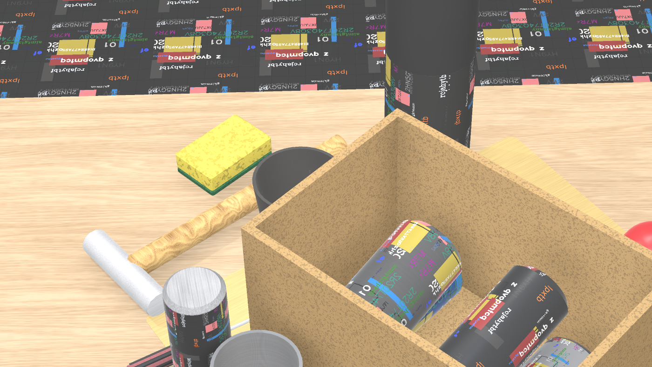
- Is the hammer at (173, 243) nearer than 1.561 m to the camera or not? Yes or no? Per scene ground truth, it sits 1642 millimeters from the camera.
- no
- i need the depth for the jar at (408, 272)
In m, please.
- 1.411 m
